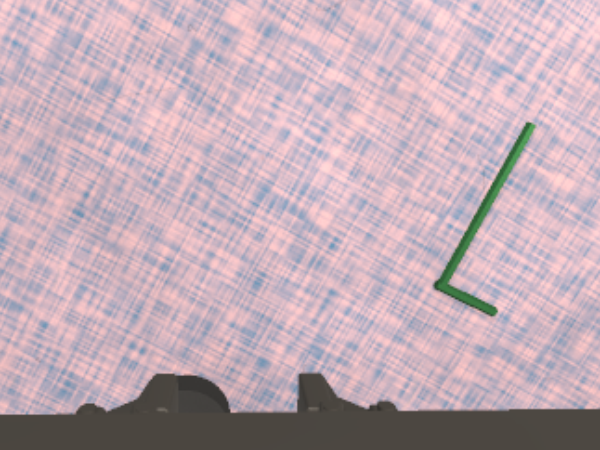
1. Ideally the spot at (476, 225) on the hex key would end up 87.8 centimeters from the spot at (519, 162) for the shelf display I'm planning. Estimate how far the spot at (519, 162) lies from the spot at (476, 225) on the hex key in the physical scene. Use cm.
~3.3 centimeters.
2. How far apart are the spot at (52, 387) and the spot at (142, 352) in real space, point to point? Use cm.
~4.3 centimeters.
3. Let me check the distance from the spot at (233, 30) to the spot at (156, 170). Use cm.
~6.5 centimeters.
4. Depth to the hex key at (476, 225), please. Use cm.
~22.2 centimeters.
